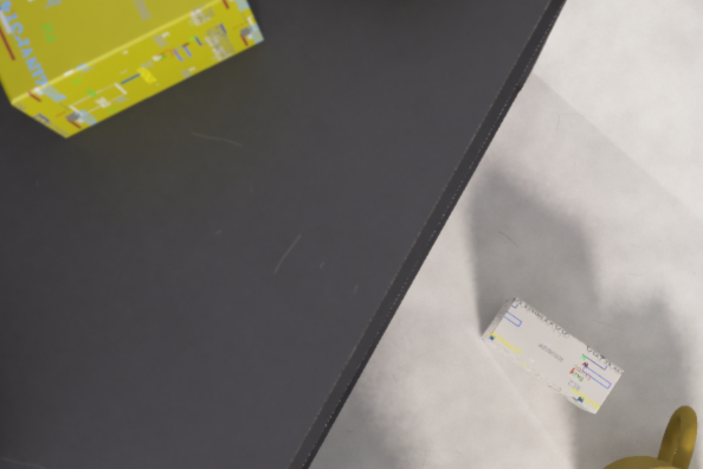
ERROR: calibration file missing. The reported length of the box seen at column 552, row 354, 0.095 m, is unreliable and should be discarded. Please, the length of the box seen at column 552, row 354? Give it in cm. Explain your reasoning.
Depth ~ 97.7 cm
Opposite edges: (496, 316), (607, 393)
Size in the image = sqrt((607 - 496)**2 + (393 - 316)**2) = 135 px
Focal length ~ 1630 px
Physical size = depth * size in the image / focal length = 97.7 * 135 / 1630 = 8.1 cm
